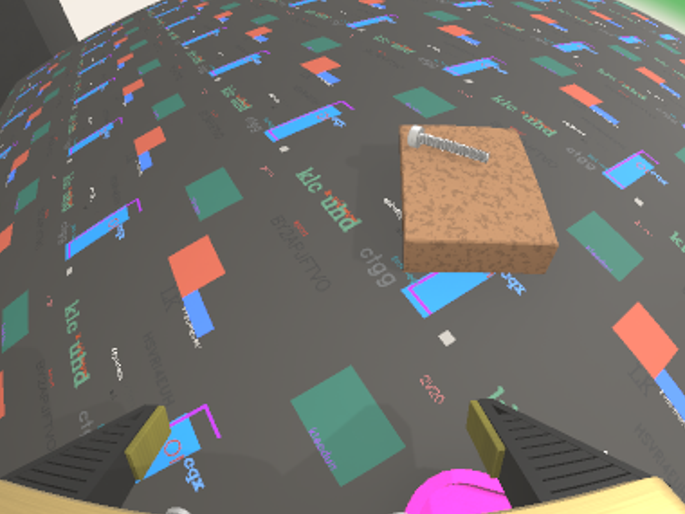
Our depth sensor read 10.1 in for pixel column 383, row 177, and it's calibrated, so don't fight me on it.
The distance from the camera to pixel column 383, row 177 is 10.1 in.
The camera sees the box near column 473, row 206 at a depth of 7.7 in.
